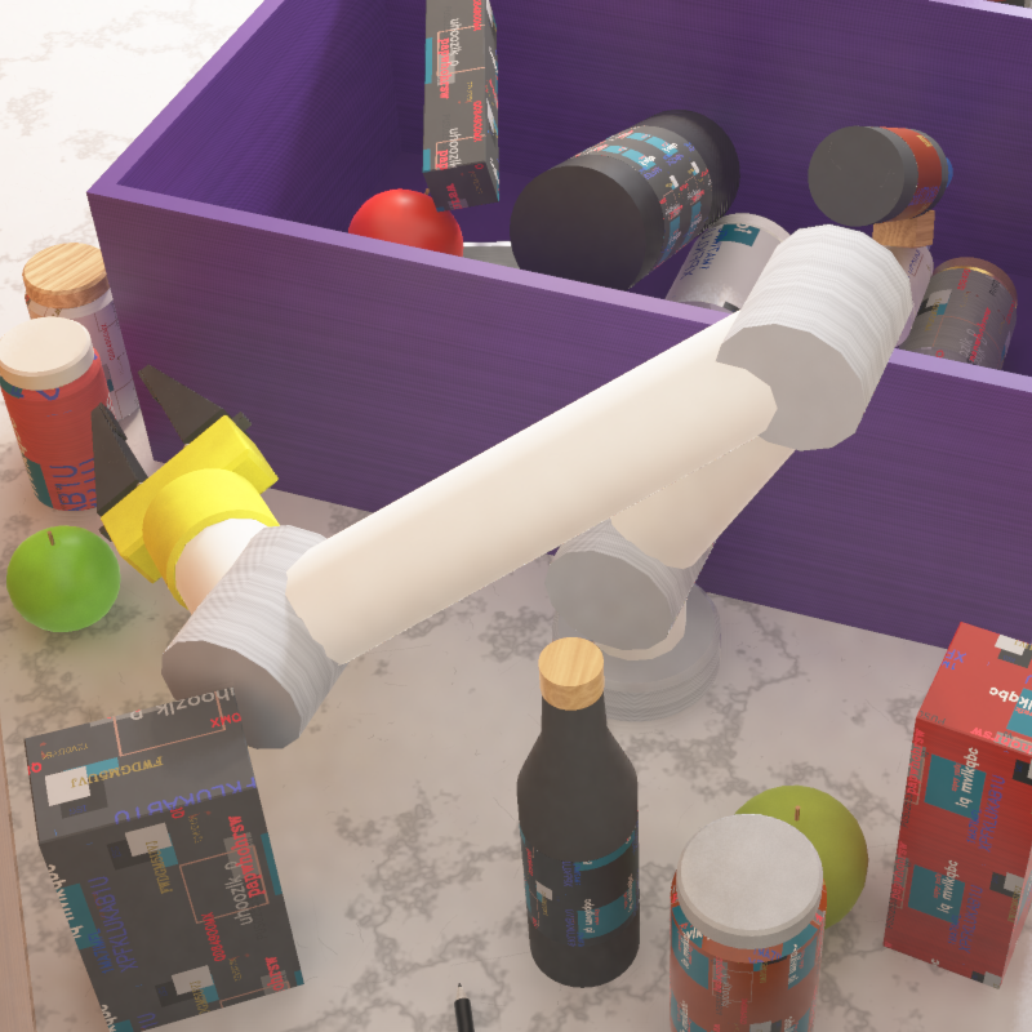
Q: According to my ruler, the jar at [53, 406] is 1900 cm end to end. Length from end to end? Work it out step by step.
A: 1900 cm can't be right, so I'll go by the picture.
Distance ≈ 124.5 cm
Edges: (34, 318), (91, 509)
Span in the image = √((91 - 34)² + (509 - 318)²) = 199 px
Focal length ≈ 1940 px
Actual span = distance × span in the image / focal length = 124.5 × 199 / 1940 = 12.8 cm
